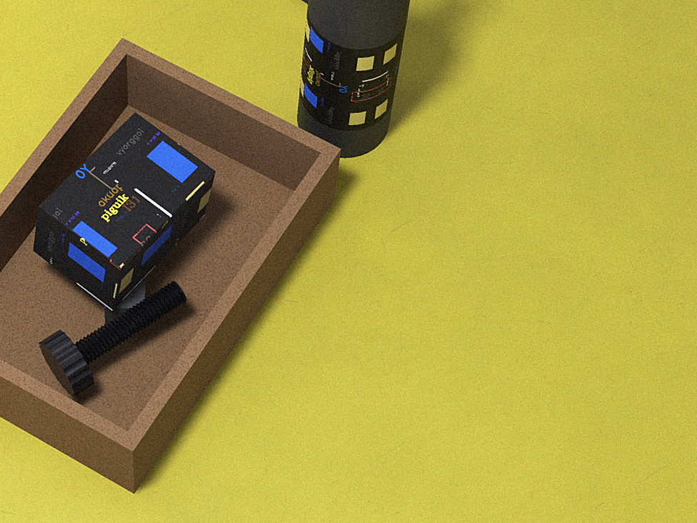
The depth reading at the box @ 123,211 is 1.5m.
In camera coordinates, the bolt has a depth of 1.5m.
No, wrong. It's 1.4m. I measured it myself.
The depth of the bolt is 1.4m.
